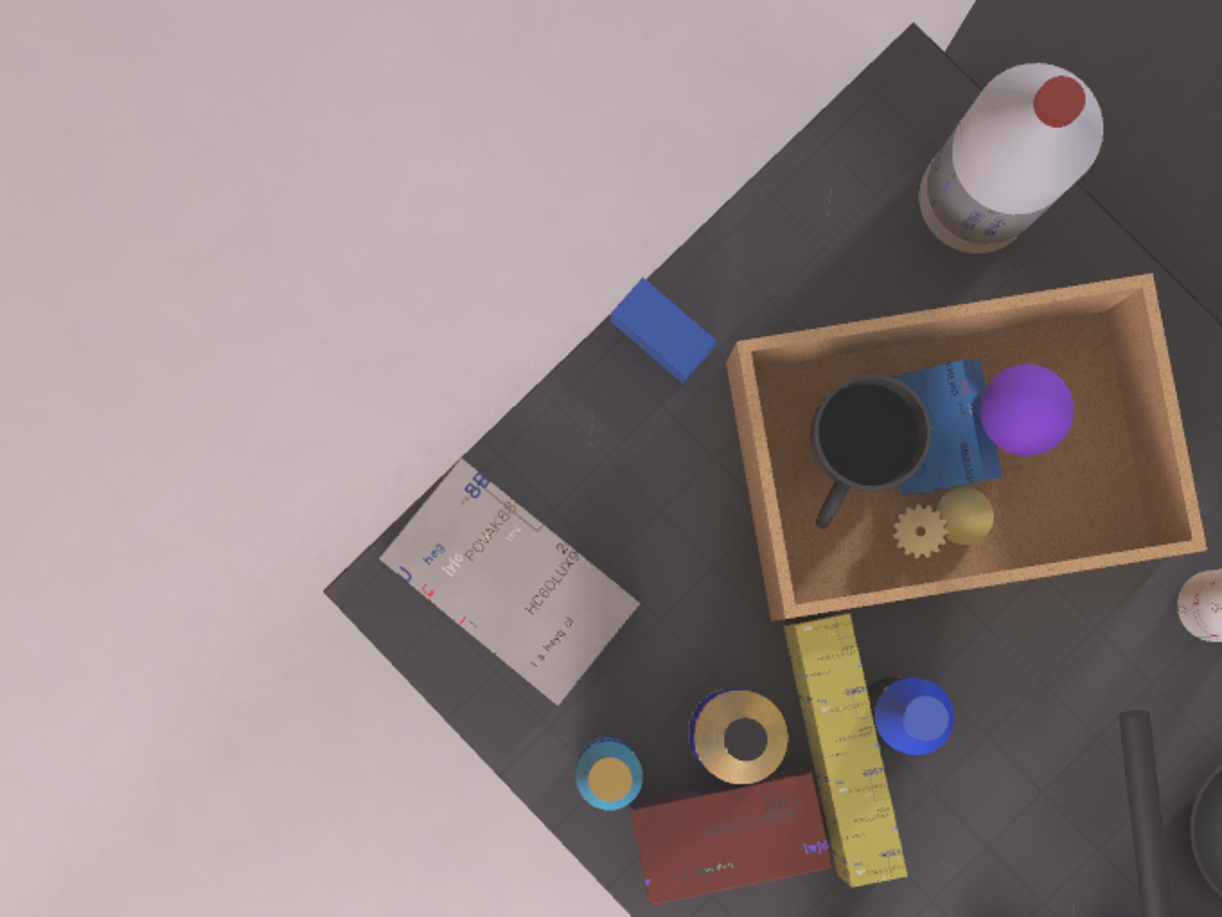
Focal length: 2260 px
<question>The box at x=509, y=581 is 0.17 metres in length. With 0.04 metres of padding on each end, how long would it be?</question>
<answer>That would be 0.25 metres.</answer>
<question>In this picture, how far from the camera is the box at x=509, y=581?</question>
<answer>1.69 metres.</answer>
